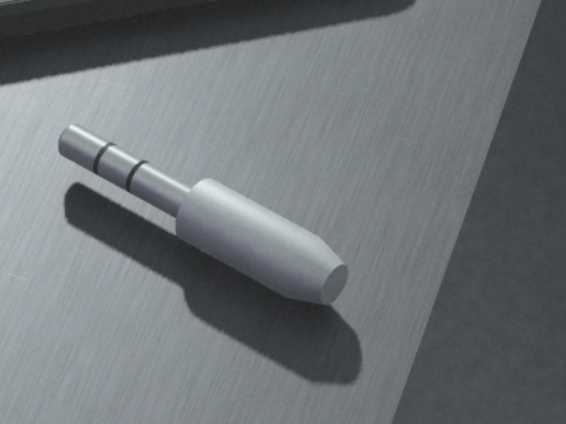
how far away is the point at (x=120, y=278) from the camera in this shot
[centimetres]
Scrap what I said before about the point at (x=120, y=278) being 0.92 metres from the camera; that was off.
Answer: 75.5 centimeters
